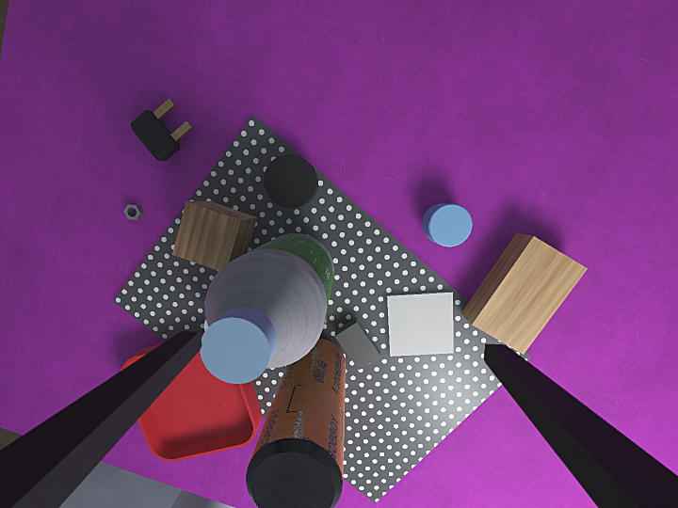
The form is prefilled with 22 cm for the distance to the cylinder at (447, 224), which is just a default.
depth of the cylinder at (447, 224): 25 cm
